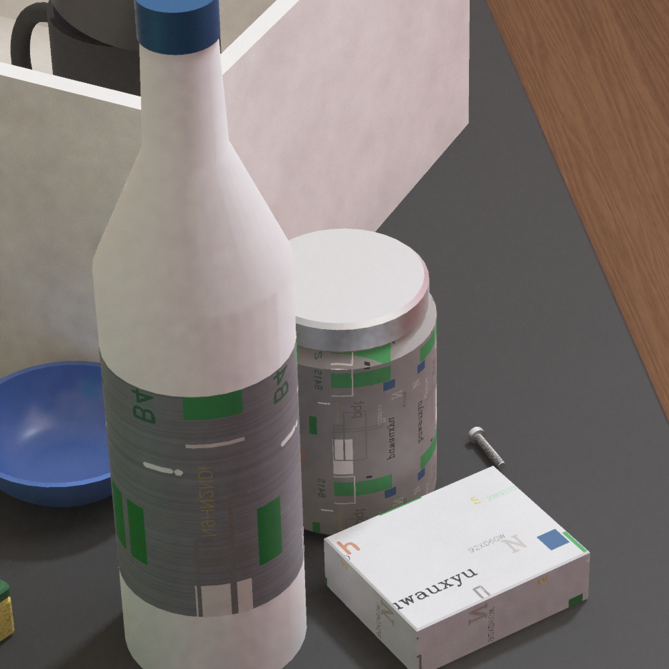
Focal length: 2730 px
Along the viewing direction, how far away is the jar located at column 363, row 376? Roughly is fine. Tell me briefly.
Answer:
Depth: 113 cm.
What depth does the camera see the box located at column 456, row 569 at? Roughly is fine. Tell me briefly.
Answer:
The box located at column 456, row 569 sits about 113 cm away.
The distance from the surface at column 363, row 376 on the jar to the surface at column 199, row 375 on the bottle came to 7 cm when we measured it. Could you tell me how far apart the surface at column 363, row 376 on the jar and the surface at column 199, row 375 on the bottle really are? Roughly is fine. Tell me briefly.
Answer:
No need to estimate: it's 7 cm.
